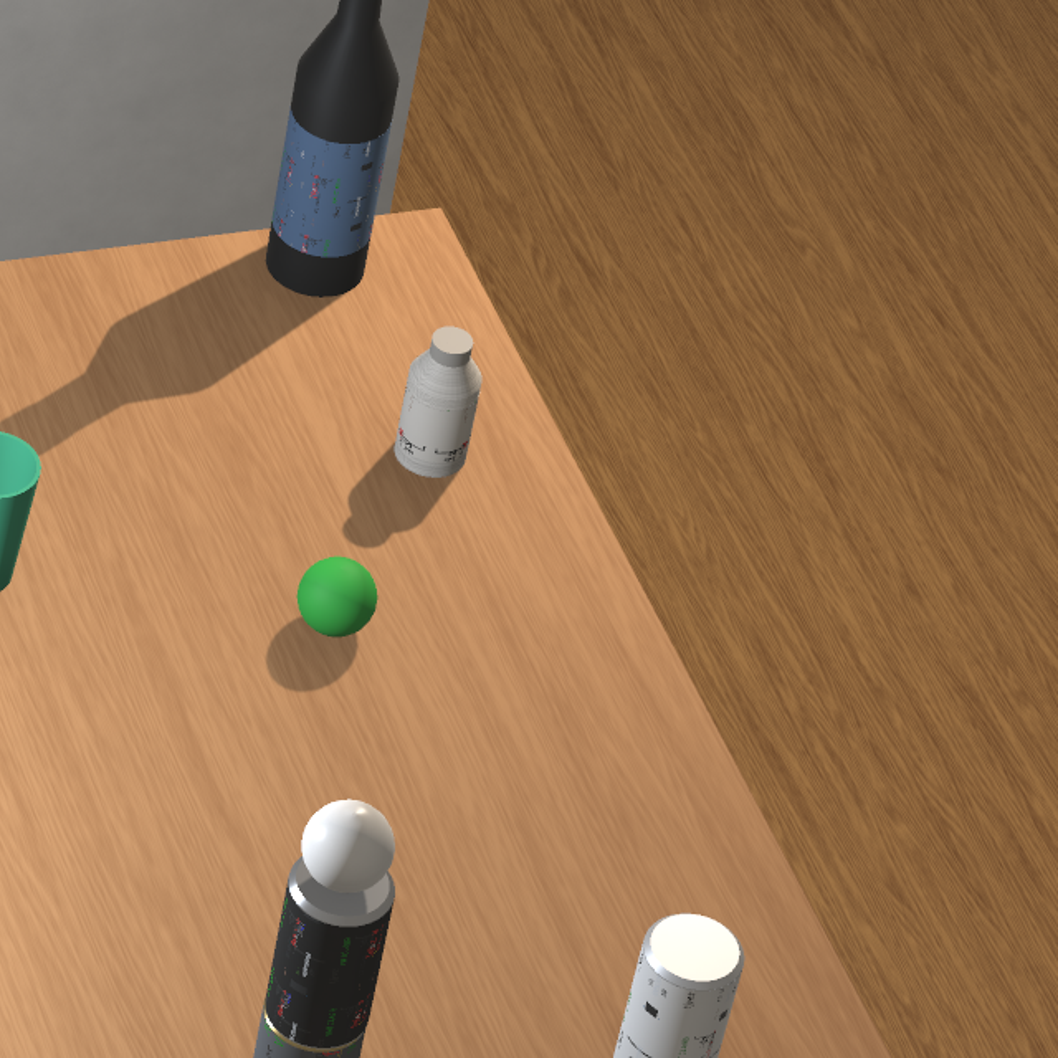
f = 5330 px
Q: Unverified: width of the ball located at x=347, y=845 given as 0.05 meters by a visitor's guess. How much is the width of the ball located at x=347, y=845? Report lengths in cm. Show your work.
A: Distance from the camera ≈ 322.1 cm
Edges: (301, 846), (394, 846)
Size in pixels = 394 − 301 = 93 px
Real size = distance from the camera × size in pixels ÷ focal length = 322.1 × 93 ÷ 5330 = 5.6 cm
